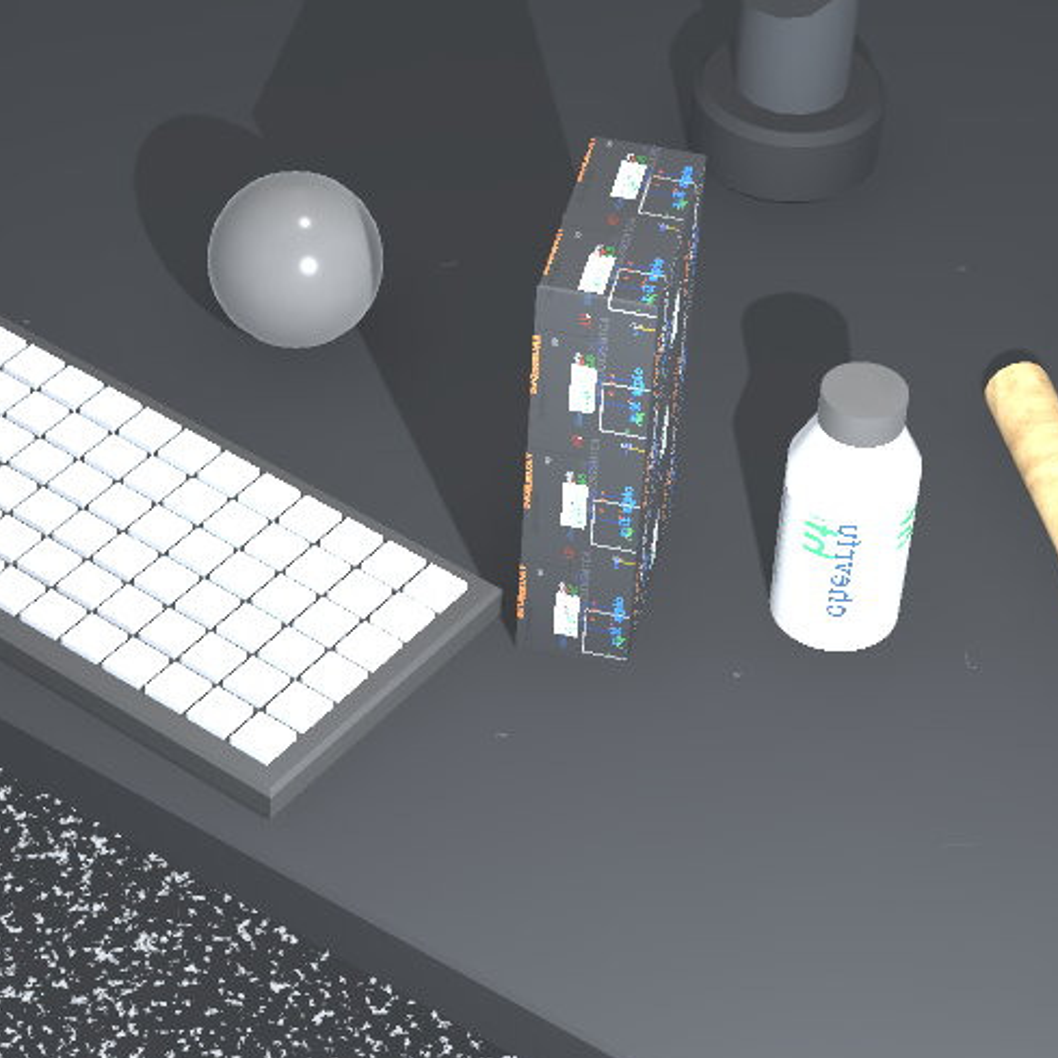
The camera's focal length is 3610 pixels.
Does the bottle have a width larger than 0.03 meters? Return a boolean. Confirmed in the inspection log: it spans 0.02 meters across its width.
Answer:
False
